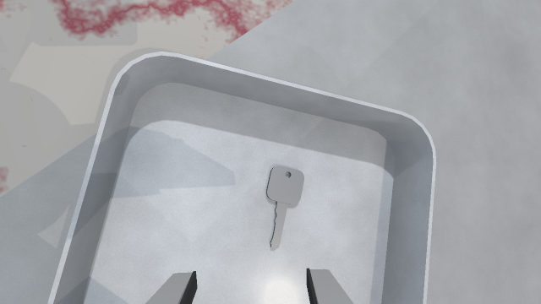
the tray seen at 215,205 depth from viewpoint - 180 millimetres.
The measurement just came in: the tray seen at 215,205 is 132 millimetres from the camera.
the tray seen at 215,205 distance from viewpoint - 132 millimetres.
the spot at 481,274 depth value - 159 millimetres.
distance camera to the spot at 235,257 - 131 millimetres.
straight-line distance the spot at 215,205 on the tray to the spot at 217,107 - 47 millimetres.
